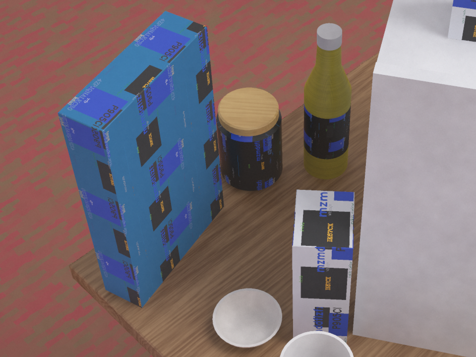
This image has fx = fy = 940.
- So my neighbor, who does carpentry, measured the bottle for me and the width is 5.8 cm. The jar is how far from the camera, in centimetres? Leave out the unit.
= 116.5
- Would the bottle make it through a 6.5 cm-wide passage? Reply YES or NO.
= YES.
